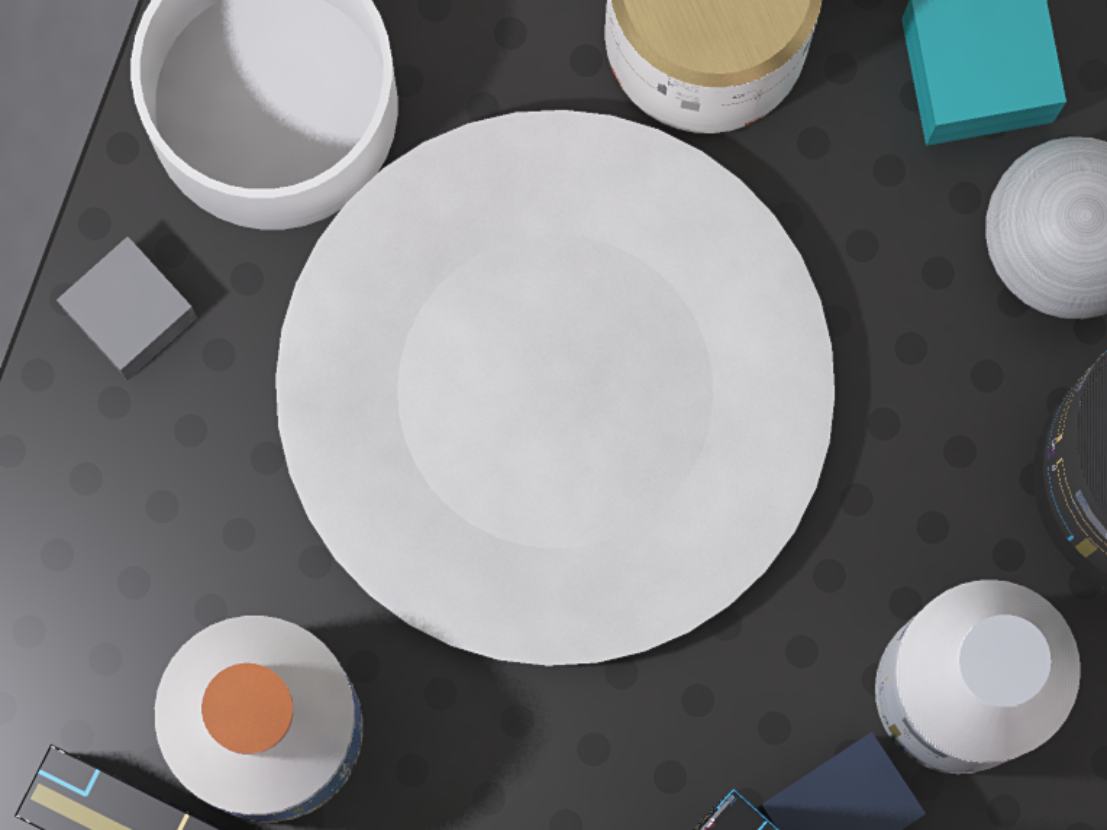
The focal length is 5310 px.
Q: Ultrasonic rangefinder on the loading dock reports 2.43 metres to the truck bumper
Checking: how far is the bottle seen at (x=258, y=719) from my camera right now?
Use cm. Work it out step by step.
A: True size ≈ 7.0 cm
Endpoints: (155, 718), (361, 718)
Size in pixels = 361 − 155 = 206 px
Distance = focal length × true size ÷ size in pixels = 5310 × 7.0 ÷ 206 = 180.4 cm
